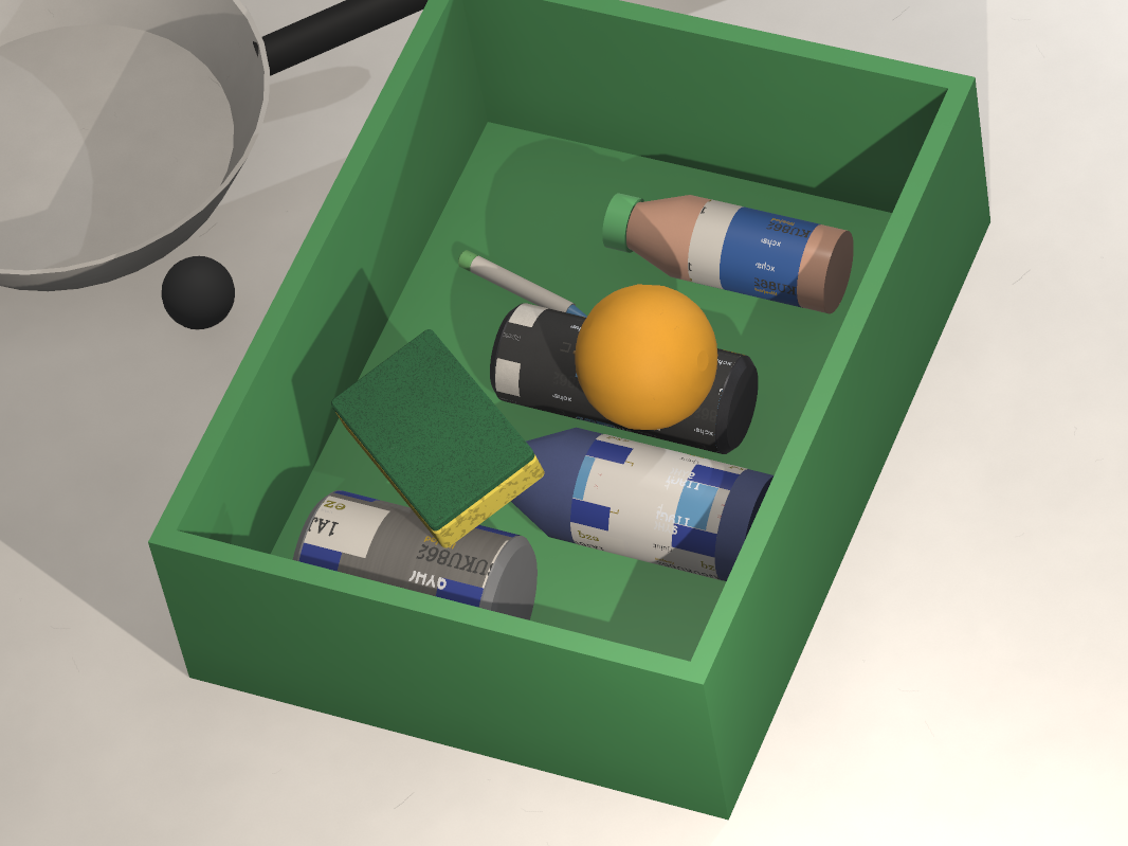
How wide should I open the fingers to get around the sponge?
0.2 ft

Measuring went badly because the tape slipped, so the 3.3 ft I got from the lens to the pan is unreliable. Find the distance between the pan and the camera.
10.8 ft

